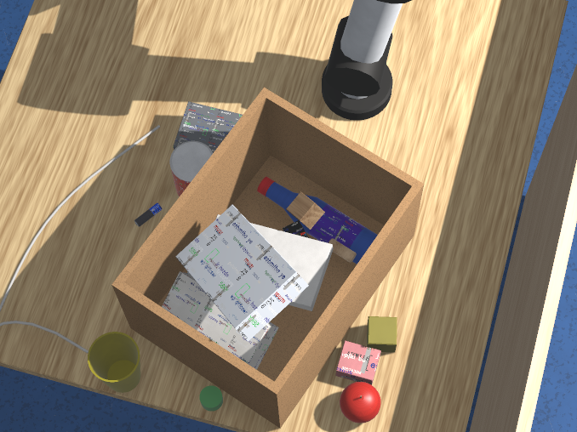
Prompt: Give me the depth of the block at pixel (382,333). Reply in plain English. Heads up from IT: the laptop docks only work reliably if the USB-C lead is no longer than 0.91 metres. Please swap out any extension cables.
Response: About 2.1 metres from the camera.

